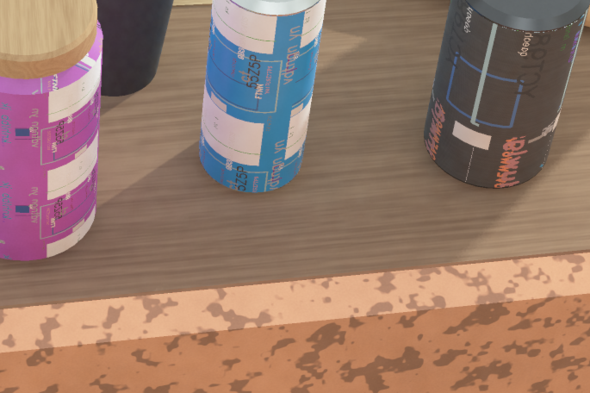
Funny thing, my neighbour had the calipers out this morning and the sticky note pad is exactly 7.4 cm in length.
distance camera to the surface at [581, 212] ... 109.3 cm
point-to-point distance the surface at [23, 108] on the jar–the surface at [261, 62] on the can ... 12 cm
